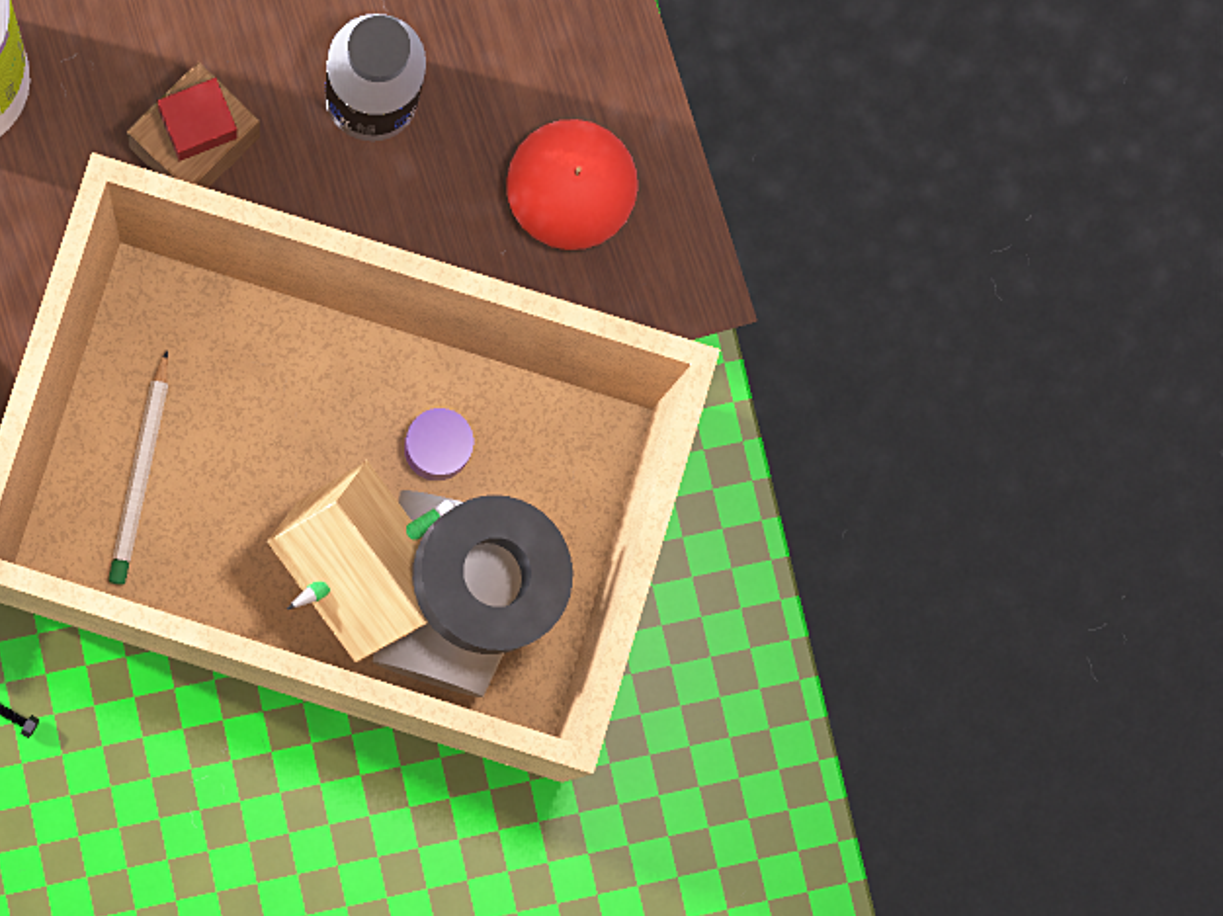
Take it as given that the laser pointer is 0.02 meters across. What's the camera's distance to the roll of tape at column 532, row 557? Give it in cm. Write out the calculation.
True size ≈ 7.4 cm
Endpoints: (423, 609), (563, 539)
Size in the image = √((563 - 423)² + (609 - 539)²) = 157 px
Focal length ≈ 3610 px
Depth = focal length × true size / size in the image = 3610 × 7.4 / 157 = 170.2 cm
